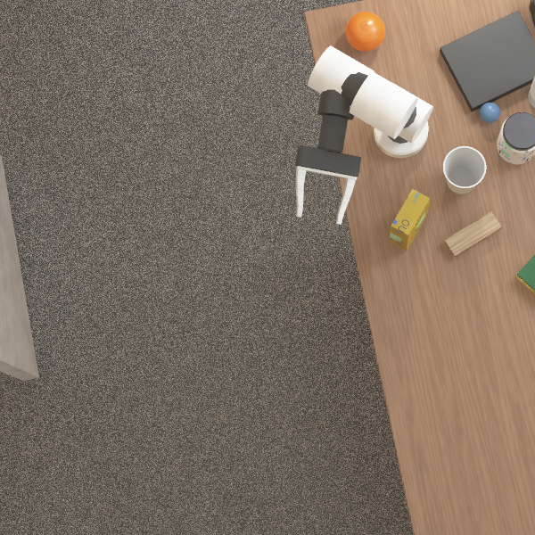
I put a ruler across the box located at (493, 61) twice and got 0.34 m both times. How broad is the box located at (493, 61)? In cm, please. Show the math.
Actual size = 34.0 cm (from the question)
There's nothing to calculate: the width is 34.0 cm.
